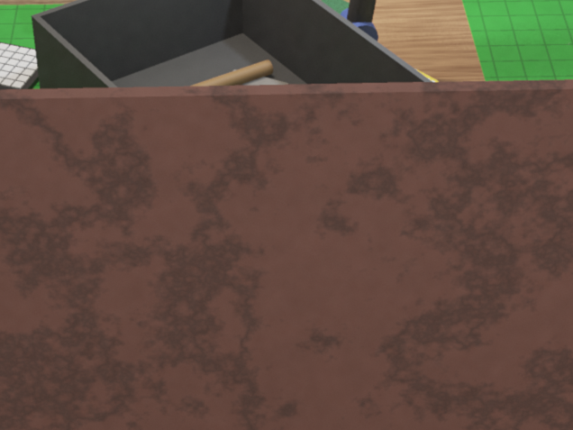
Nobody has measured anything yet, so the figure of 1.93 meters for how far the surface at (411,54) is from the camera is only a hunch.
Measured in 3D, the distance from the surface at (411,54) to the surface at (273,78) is 0.25 meters.
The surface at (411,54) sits 2.66 meters from the camera.
